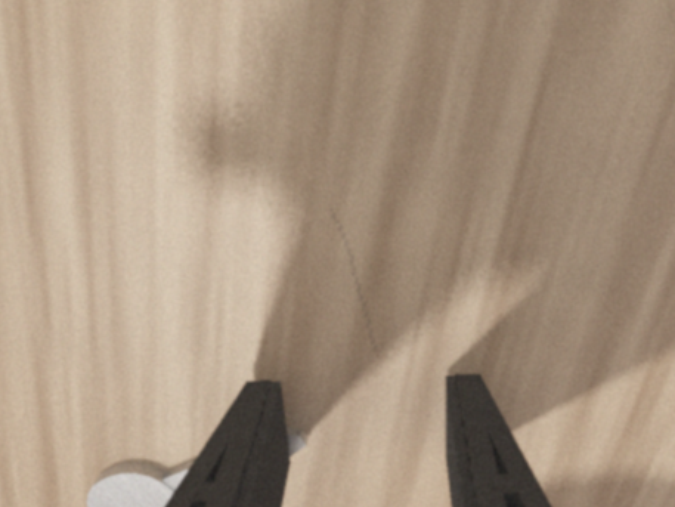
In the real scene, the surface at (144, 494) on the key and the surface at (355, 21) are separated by 0.09 m, point to point.
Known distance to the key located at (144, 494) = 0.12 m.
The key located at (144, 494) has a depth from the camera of 0.12 m.
